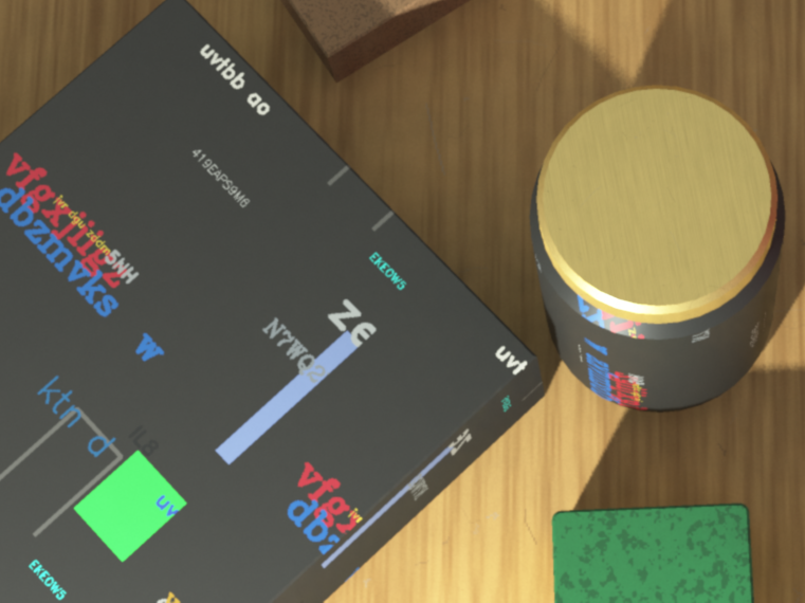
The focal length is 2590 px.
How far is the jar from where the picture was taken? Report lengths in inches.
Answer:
31 in.
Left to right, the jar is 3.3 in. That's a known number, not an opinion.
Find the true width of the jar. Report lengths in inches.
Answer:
3.3 in.
